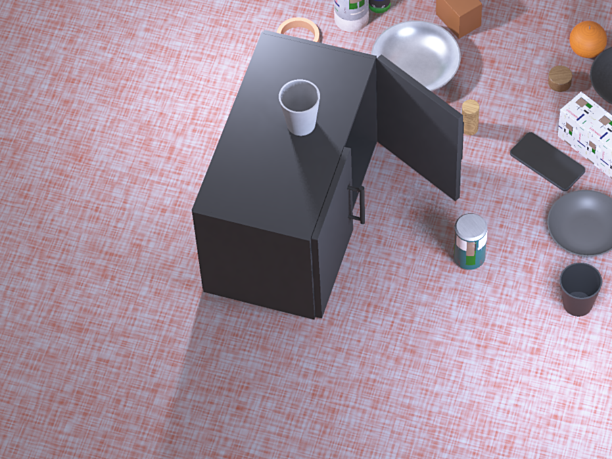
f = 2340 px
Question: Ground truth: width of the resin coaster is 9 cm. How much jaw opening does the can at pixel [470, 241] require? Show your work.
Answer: Depth ≈ 474.8 cm
Edges: (454, 240), (485, 242)
Apparent size = √((485 - 454)² + (242 - 240)²) = 31 px
Physical size = depth × apparent size / focal length = 474.8 × 31 / 2340 = 6.3 cm
